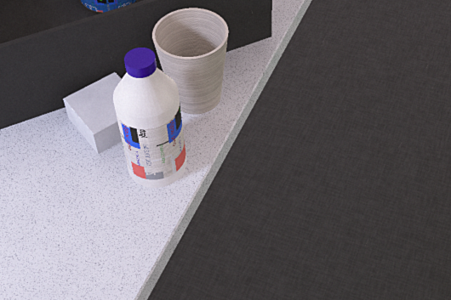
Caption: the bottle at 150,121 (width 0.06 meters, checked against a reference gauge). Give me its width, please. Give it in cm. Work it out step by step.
Physical size = 6.0 cm (from the question)
So the width is 6.0 cm.
